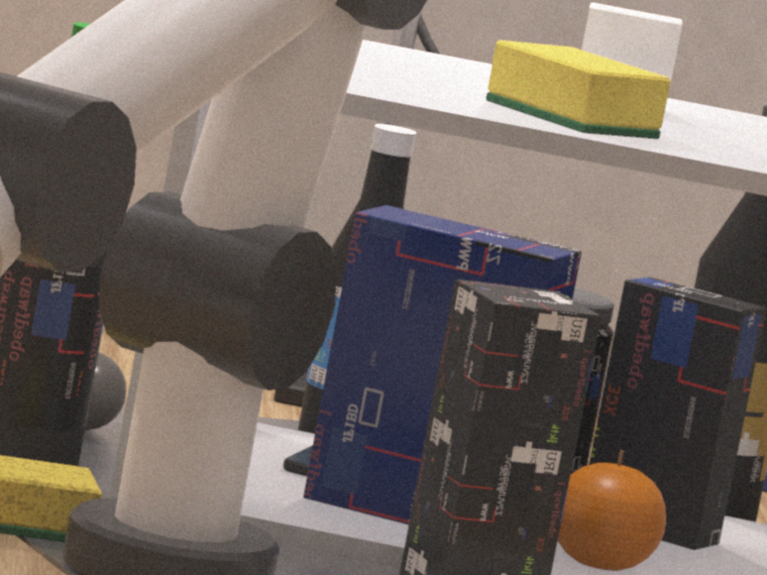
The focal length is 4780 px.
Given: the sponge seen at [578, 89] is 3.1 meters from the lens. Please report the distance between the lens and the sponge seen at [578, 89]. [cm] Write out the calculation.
Depth ≈ 310.0 cm (as stated)
There's nothing to calculate: the depth is 310.0 cm.
